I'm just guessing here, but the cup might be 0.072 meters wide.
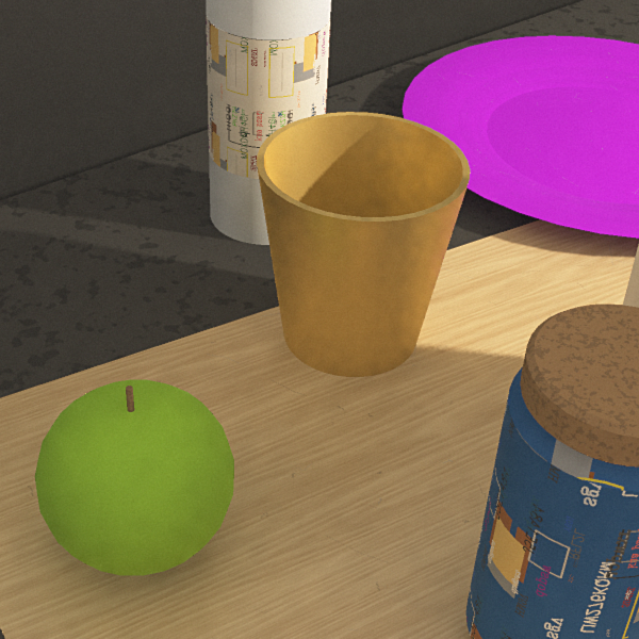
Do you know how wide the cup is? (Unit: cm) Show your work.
Distance from the camera: about 47.4 cm
Opposite edges: (272, 256), (453, 228)
Size in the image = sqrt((453 - 272)^2 + (256 - 228)^2) = 183 px
Focal length: about 1120 px
Real size = distance from the camera * size in the image / focal length = 47.4 * 183 / 1120 = 7.7 cm
